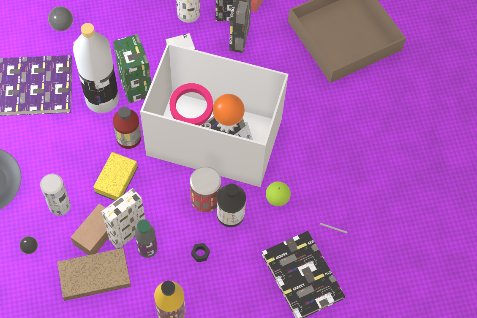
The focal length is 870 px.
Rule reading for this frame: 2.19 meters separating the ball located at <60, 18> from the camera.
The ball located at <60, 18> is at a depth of 2.19 meters.
